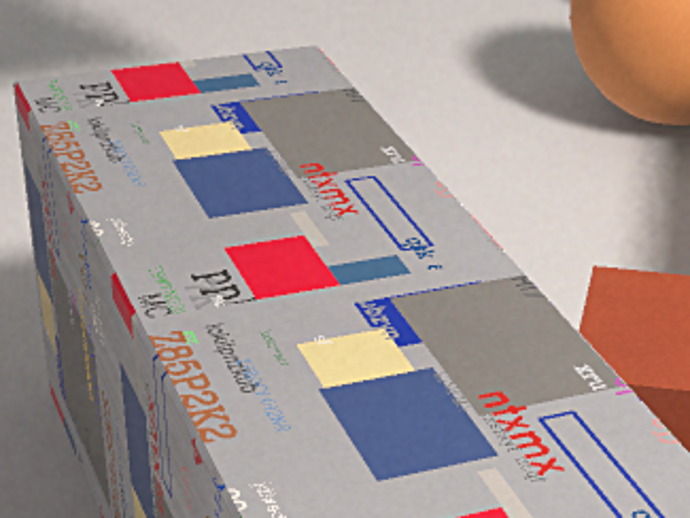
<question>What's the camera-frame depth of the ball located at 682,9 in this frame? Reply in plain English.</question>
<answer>Its depth is about 492 millimeters.</answer>
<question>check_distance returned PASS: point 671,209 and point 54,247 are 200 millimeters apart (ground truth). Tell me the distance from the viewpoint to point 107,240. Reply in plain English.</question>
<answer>306 millimeters.</answer>
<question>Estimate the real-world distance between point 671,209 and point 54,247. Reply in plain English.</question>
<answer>The stated value is 200 millimeters.</answer>
